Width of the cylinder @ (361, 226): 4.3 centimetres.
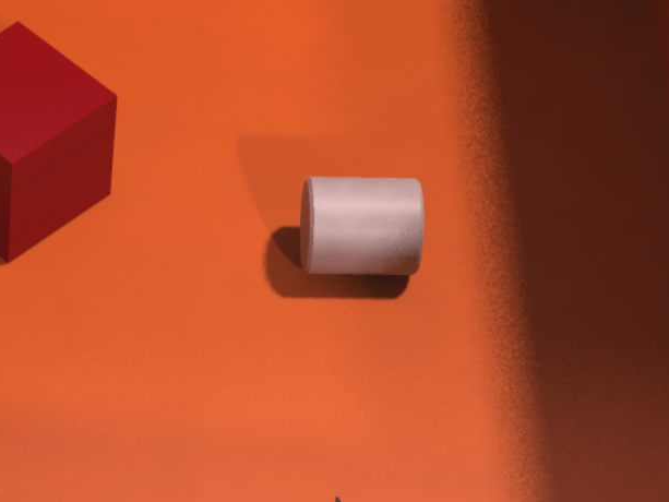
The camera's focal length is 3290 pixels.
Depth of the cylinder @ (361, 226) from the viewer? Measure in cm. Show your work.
Real span: about 4.3 cm (from the question)
Edge pixels: (300, 225), (422, 226)
Span in pixels = sqrt((422 - 300)^2 + (226 - 225)^2) = 122 px
Depth = focal length * real span / span in pixels = 3290 * 4.3 / 122 = 116.0 cm
